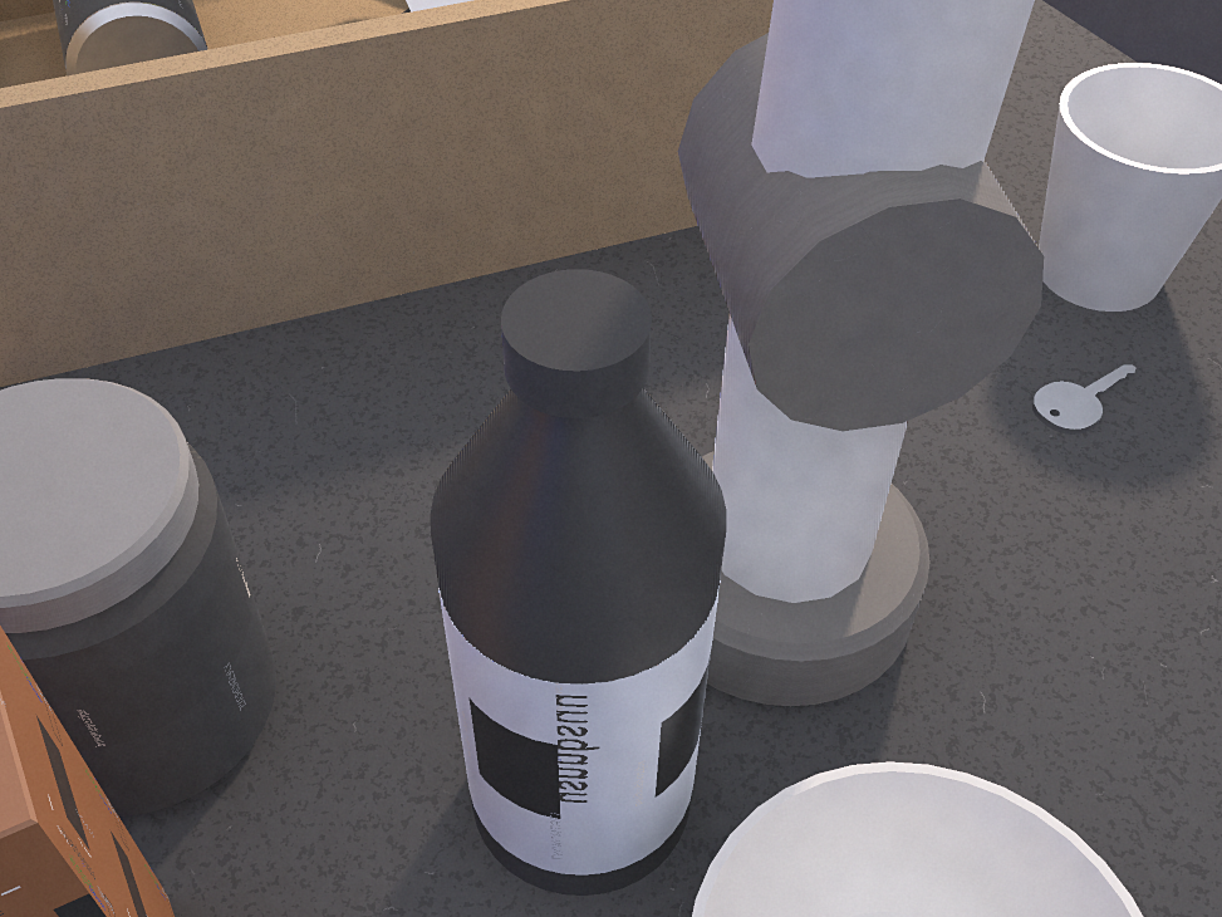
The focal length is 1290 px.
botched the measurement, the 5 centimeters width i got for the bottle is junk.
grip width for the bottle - 7 centimeters
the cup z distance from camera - 50 centimeters
